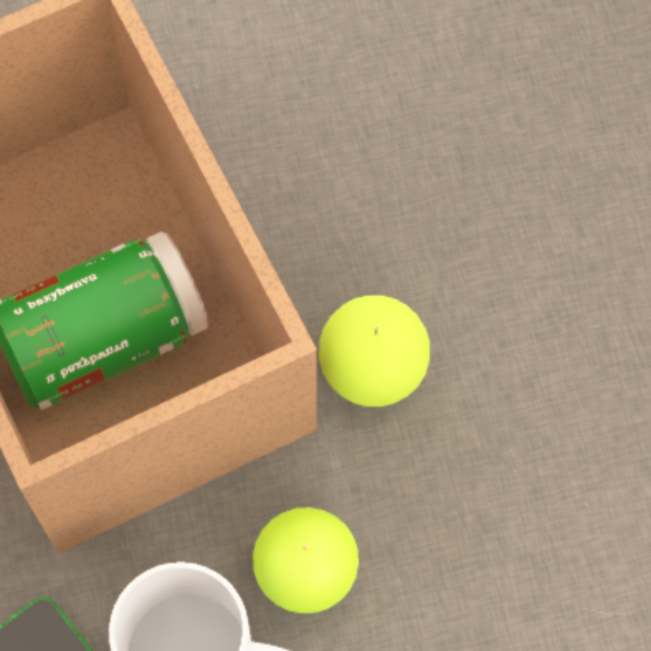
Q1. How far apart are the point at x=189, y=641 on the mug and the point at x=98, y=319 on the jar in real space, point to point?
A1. 0.23 m

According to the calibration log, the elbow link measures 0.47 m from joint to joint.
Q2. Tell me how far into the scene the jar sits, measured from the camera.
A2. 1.21 m

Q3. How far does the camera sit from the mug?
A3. 1.22 m

